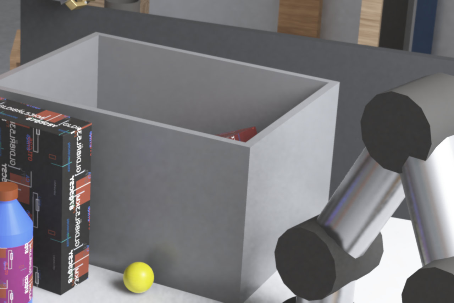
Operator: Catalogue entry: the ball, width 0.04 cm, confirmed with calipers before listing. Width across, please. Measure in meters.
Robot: 0.04 cm can't be right. It looks like about 0.04 m.
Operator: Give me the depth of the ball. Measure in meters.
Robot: 1.67 m
